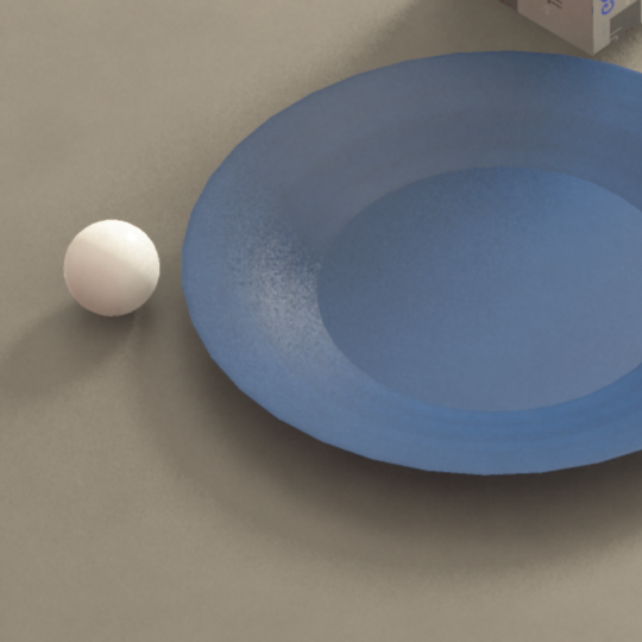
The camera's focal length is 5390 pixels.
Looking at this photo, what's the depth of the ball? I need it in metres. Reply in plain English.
The range from the camera to the ball is 2.23 m.
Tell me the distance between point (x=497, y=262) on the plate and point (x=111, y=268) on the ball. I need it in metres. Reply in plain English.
From point (x=497, y=262) on the plate to point (x=111, y=268) on the ball it is 0.17 m.
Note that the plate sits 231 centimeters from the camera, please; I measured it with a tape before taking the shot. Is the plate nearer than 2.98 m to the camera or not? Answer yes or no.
yes
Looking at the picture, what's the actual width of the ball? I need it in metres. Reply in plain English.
The span of the ball from edge to edge is 0.04 m.
